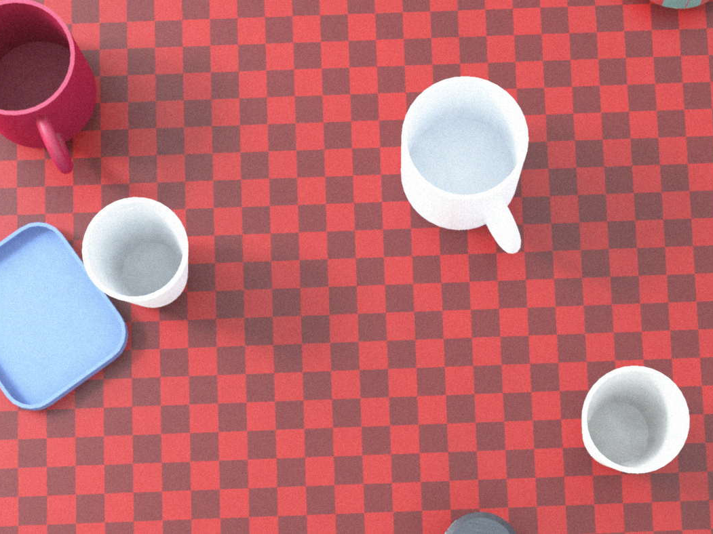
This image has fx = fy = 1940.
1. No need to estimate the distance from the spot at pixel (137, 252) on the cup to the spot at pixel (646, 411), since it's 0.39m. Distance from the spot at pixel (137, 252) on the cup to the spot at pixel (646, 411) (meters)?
0.39
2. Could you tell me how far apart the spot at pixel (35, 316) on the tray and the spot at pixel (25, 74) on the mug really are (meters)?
0.18
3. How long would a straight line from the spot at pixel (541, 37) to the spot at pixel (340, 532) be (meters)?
0.4
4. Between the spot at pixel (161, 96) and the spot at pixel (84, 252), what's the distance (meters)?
0.18
